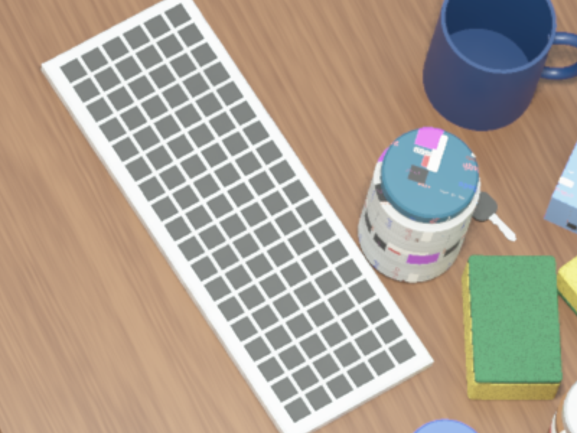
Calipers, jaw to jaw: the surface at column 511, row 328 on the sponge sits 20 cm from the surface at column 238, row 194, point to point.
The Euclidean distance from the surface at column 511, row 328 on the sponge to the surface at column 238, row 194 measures 20 cm.
